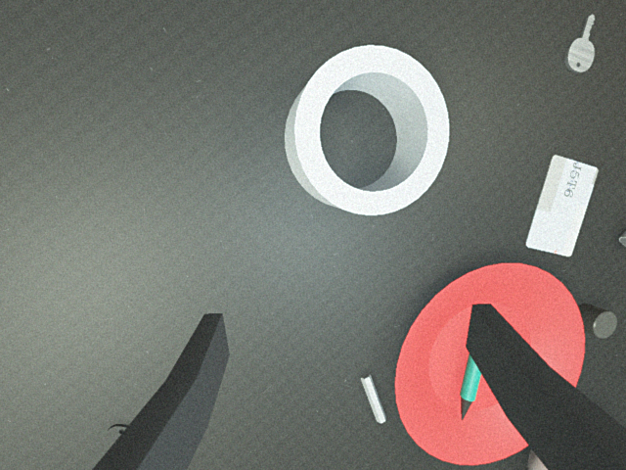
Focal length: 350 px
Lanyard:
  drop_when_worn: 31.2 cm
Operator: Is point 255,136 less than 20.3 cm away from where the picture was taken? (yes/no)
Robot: no
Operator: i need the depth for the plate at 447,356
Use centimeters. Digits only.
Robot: 32.6
